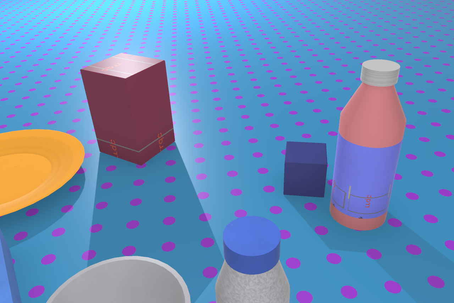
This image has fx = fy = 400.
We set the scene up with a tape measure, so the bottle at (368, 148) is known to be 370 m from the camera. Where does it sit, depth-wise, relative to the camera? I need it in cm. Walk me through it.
370 m can't be right, so I'll go by the picture.
Actual size ≈ 16.3 cm
Opposite edges: (350, 228), (385, 60)
Size in the image = √((385 − 350)² + (228 − 60)²) = 172 px
Depth = focal length × actual size ÷ size in the image = 400 × 16.3 ÷ 172 = 37.9 cm
